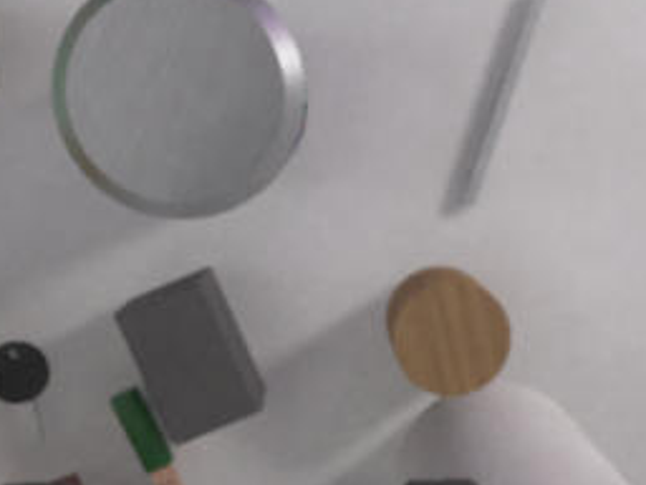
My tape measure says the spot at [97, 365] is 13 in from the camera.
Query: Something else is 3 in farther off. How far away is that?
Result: Going by the figure you gave, it's 16 in.
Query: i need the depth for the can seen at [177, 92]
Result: That's 7.3 in.
